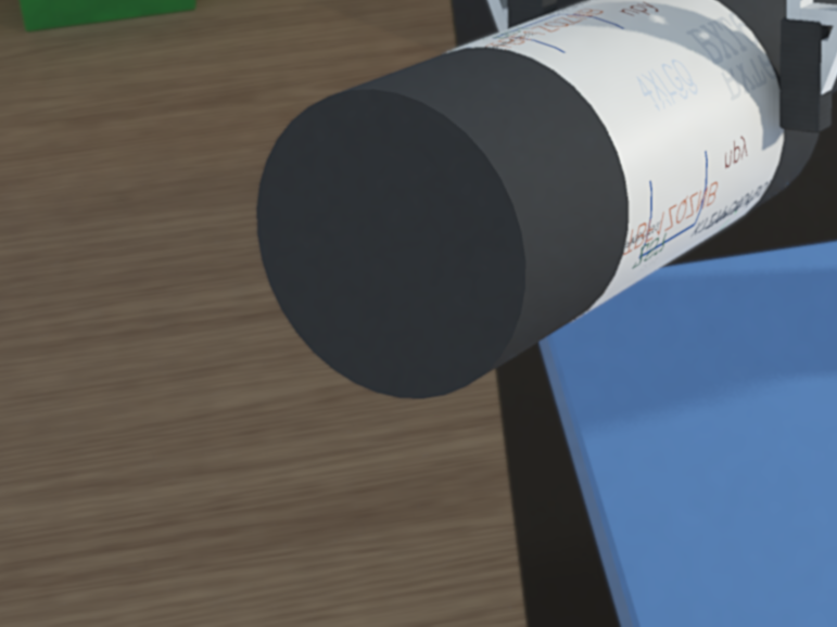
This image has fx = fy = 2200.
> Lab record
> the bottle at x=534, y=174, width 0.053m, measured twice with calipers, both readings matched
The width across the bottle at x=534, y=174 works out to 0.053m.
